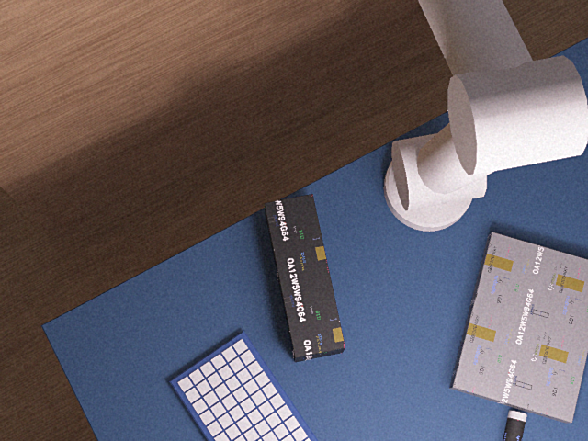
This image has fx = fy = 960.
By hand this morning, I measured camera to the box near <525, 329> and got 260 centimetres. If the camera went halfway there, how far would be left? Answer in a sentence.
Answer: It works out to 130 centimetres.
